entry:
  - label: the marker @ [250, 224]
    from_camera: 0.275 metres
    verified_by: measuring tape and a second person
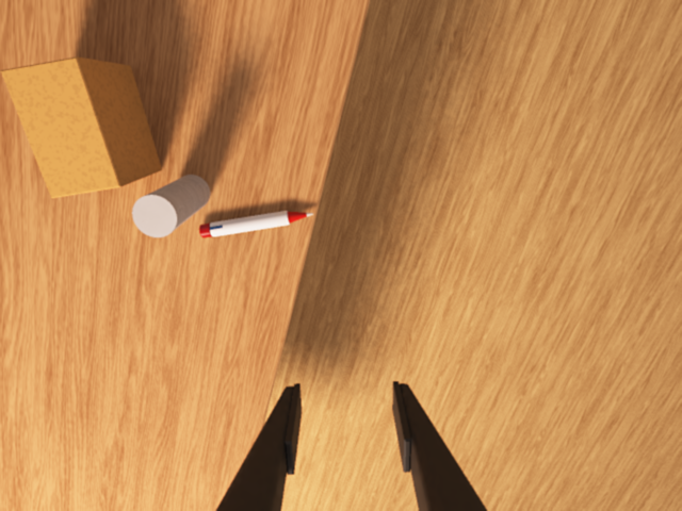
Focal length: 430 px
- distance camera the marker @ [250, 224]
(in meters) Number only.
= 0.275
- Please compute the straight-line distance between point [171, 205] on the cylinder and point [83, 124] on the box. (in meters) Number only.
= 0.056
